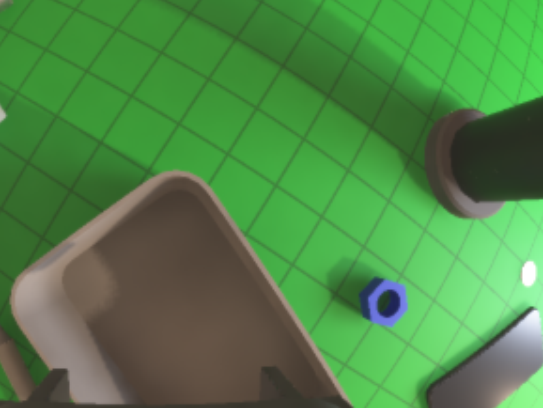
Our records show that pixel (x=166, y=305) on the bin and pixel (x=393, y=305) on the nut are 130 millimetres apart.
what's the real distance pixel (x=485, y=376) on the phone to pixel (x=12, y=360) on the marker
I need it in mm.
302
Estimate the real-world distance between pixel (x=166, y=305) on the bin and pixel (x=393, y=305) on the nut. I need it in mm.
130
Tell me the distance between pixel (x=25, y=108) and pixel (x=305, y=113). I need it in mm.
159
